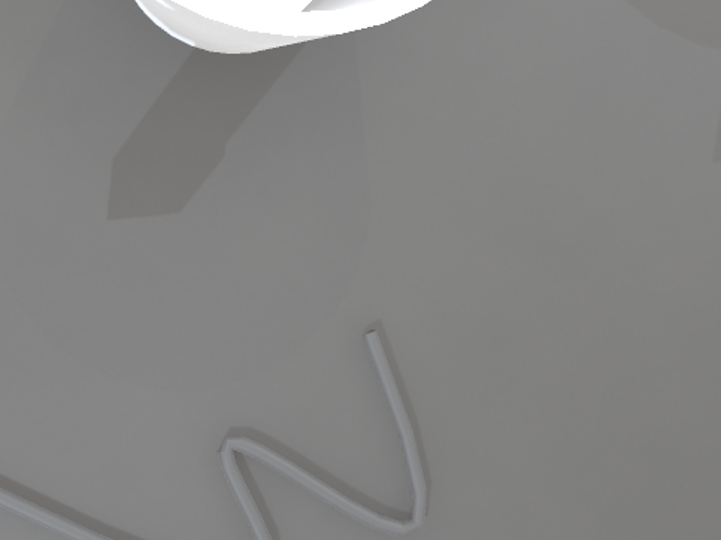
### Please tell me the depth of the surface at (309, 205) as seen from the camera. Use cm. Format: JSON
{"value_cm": 20.7}

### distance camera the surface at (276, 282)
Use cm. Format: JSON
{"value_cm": 20.6}

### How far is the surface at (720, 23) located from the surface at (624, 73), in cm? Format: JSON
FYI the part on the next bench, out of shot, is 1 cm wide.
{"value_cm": 2.4}

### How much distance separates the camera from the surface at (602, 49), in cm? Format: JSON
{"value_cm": 22}

